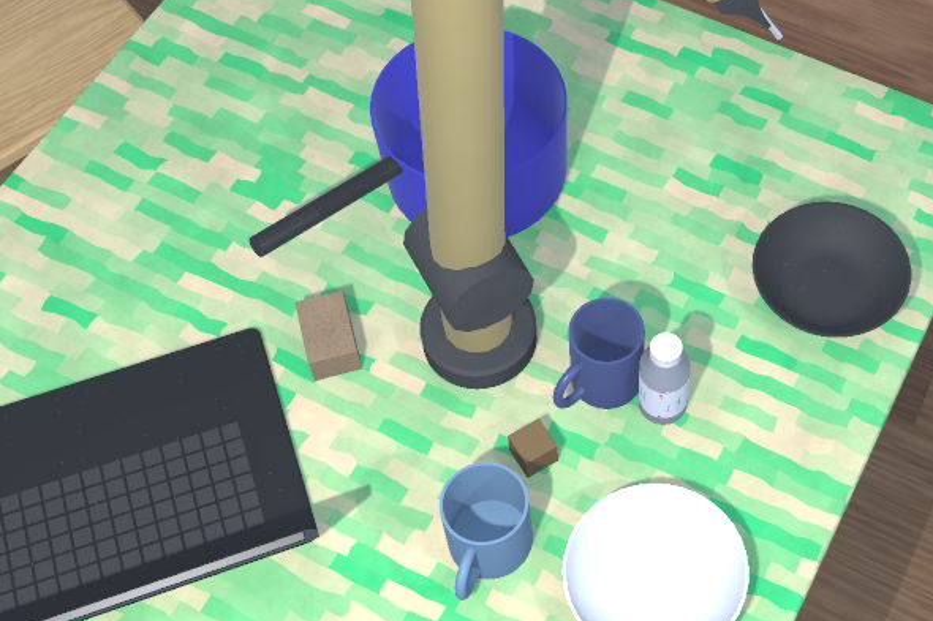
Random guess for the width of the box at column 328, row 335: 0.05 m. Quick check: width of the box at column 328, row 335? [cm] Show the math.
Depth: about 149.9 cm
Opposite edges: (304, 341), (352, 329)
Size in pixels = sqrt((352 - 304)^2 + (341 - 329)^2) = 49 px
Focal length: about 1530 px
True size = depth * size in pixels / focal length = 149.9 * 49 / 1530 = 4.8 cm
